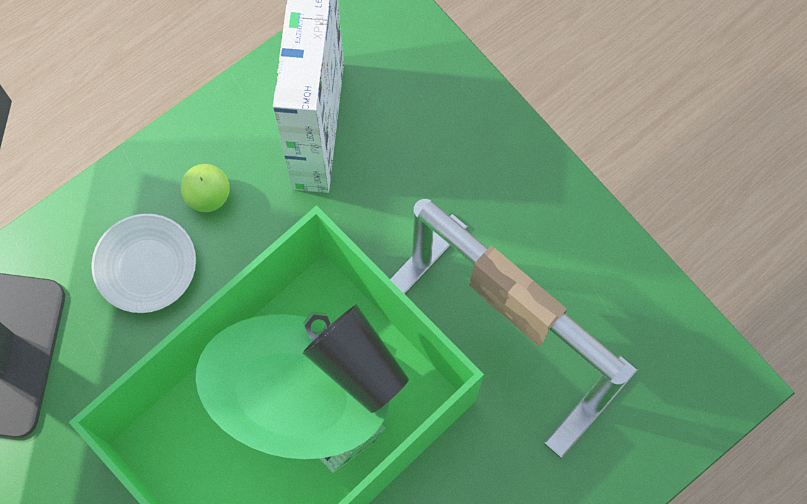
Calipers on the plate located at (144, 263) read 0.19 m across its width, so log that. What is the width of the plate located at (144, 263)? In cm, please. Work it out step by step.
Actual size = 19.0 cm (your figure)
There's nothing to calculate: the width is 19.0 cm.
